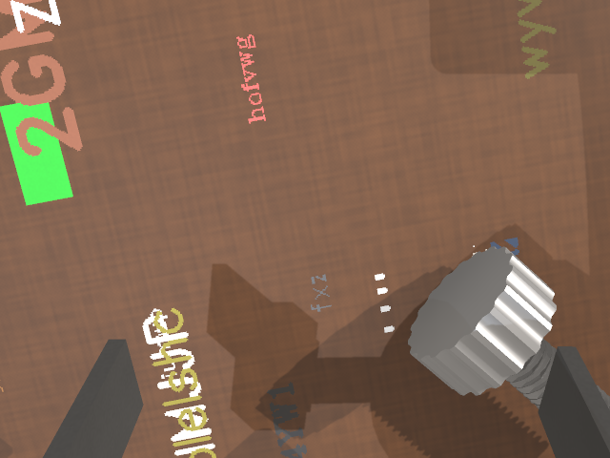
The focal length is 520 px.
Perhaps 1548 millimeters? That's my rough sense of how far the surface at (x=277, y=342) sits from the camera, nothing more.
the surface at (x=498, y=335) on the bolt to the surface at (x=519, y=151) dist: 60 millimeters.
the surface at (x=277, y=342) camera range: 161 millimeters.
